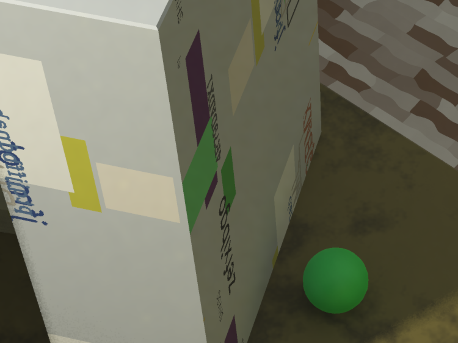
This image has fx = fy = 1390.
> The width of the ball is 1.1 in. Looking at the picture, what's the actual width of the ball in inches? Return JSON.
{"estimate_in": 1.1}
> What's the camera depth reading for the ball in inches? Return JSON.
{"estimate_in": 23.4}
